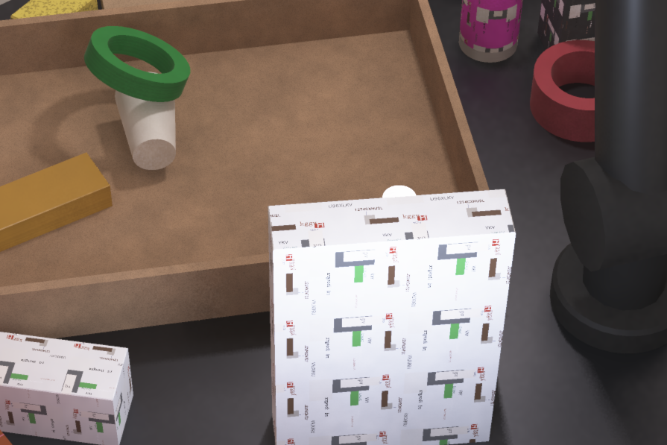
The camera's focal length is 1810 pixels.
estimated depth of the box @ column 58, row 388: 1.66m.
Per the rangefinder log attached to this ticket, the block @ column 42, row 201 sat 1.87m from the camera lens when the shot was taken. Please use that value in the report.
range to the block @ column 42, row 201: 1.87m.
